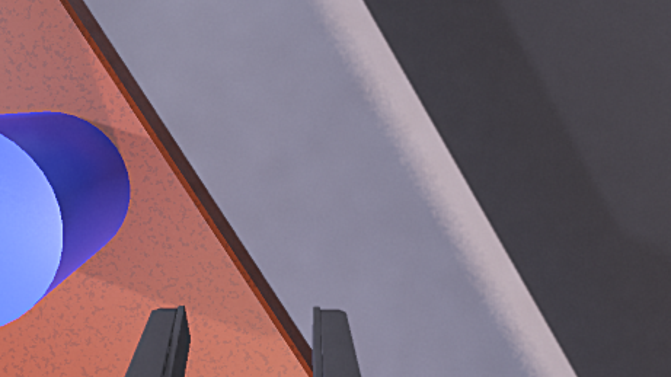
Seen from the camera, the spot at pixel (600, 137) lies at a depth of 52.8 centimetres.
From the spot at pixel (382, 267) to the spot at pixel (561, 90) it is 65.5 centimetres.
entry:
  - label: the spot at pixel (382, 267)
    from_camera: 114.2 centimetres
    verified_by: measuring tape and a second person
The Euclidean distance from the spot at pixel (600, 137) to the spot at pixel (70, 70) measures 46.2 centimetres.
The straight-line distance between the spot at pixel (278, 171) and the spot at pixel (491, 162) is 39.8 centimetres.
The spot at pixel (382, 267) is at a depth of 114.2 centimetres.
